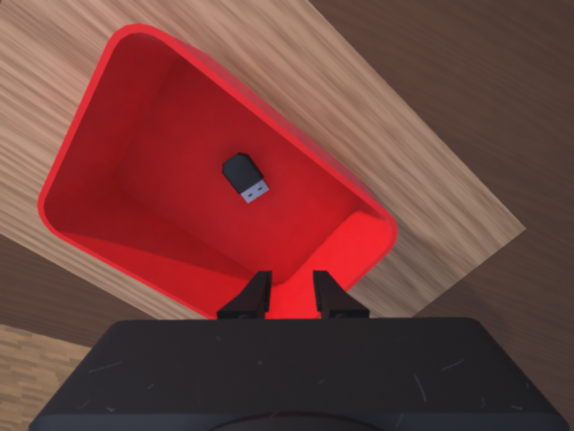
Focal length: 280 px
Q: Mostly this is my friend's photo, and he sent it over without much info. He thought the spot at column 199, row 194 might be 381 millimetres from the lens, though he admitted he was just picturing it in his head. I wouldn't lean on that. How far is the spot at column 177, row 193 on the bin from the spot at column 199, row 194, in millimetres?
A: 21
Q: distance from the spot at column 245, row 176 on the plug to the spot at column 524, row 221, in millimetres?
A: 282
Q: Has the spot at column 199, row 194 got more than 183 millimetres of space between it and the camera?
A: Yes
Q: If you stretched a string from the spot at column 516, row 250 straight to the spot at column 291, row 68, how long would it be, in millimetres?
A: 295
